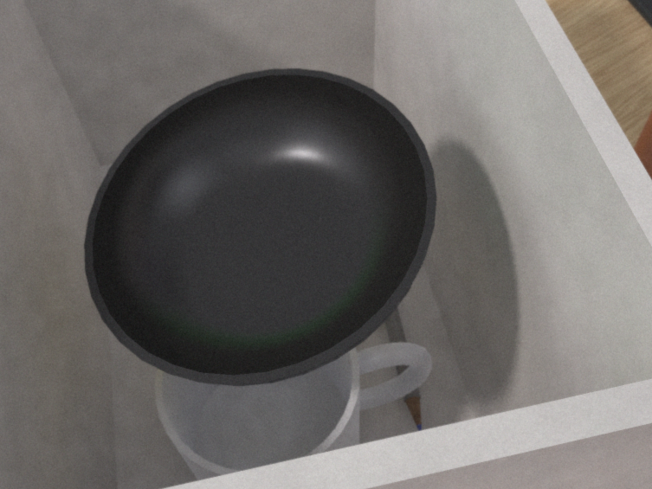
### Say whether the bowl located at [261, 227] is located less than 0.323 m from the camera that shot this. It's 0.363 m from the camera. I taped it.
no

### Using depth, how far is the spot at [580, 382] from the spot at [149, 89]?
0.412 m

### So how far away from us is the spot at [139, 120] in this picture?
0.608 m

